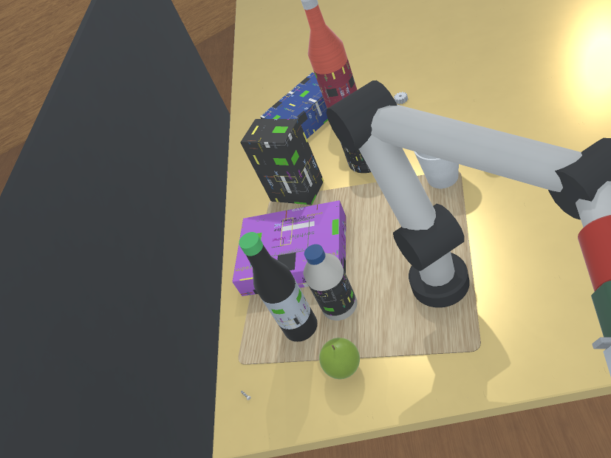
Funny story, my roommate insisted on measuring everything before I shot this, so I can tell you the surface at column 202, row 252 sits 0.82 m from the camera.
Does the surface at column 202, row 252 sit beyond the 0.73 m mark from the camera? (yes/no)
yes
